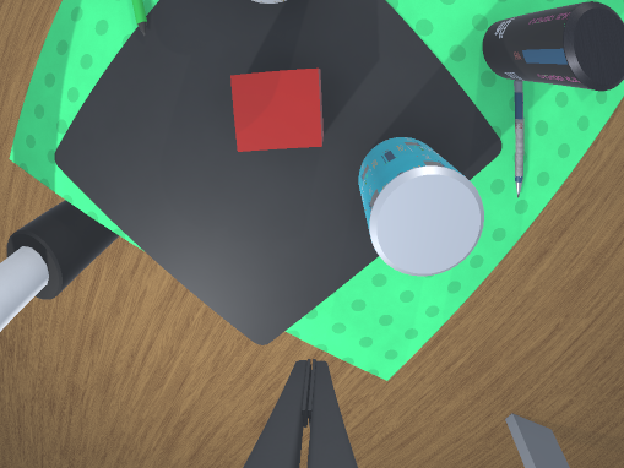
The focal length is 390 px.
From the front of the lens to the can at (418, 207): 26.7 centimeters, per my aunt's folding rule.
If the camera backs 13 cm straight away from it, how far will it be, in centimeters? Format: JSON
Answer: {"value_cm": 39.7}
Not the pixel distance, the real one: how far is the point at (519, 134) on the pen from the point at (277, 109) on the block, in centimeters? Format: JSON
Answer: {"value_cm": 25}
